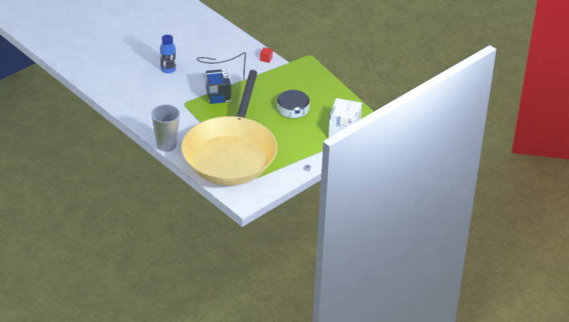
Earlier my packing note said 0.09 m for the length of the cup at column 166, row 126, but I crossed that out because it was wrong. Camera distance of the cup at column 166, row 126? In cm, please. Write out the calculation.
True span ≈ 11.7 cm
Edge pixels: (165, 104), (165, 151)
Apparent span = 151 - 104 = 47 px
Focal length ≈ 1480 px
Distance from the camera = focal length * true span / apparent span = 1480 * 11.7 / 47 = 368.4 cm
